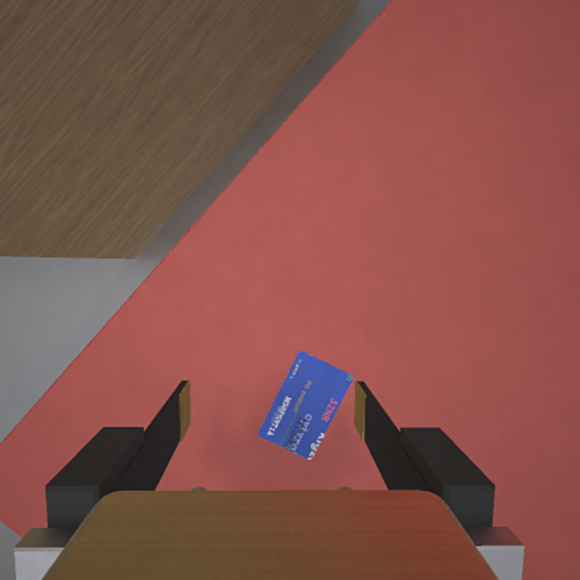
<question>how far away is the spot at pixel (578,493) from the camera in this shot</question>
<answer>28.8 centimeters.</answer>
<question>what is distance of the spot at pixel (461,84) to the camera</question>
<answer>24.7 centimeters.</answer>
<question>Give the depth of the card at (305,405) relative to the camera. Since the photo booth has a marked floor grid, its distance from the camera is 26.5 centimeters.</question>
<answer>26.5 centimeters.</answer>
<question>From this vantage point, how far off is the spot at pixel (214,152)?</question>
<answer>97.5 centimeters.</answer>
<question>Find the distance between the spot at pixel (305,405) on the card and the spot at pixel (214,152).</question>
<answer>95.1 centimeters.</answer>
